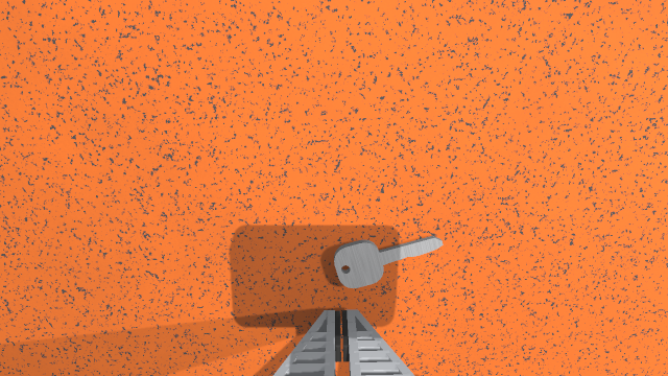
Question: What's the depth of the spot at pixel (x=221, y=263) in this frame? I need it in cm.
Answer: 14.4 centimetres from the camera.

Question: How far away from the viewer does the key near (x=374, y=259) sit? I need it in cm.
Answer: It's about 14.1 centimetres away.

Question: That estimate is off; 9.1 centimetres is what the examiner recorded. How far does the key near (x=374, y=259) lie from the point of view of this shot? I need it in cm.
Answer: 9.1 centimetres from the camera.

